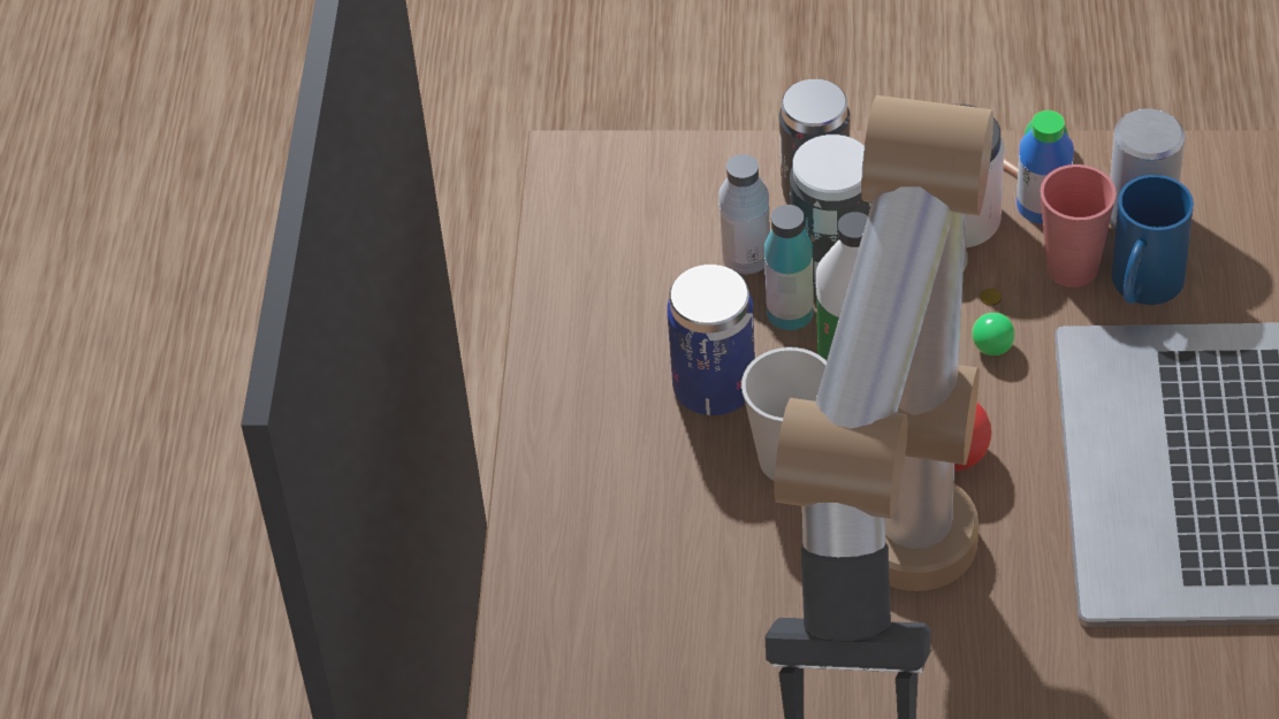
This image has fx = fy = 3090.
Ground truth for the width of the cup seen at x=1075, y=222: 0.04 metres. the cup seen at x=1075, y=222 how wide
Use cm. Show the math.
True size ≈ 4.0 cm (given)
Answer: 4.0 cm
